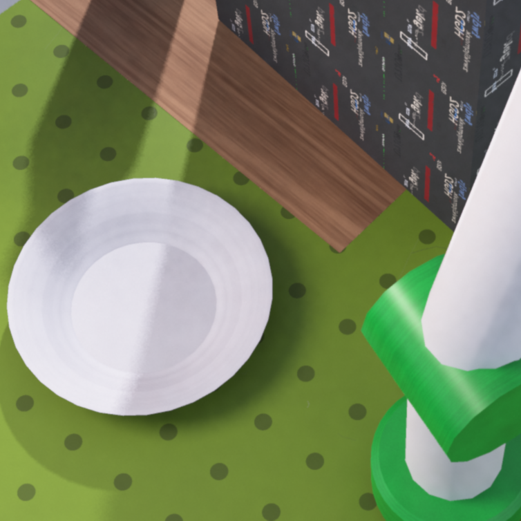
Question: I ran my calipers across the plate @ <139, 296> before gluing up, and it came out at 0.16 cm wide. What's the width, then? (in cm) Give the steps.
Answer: 0.16 cm can't be right, so I'll go by the picture.
Depth ≈ 88.7 cm
Edges: (7, 296), (271, 296)
Size in the image = 271 - 7 = 264 px
Focal length ≈ 1670 px
Actual size = depth · size in the image / focal length = 88.7 · 264 / 1670 = 14.0 cm
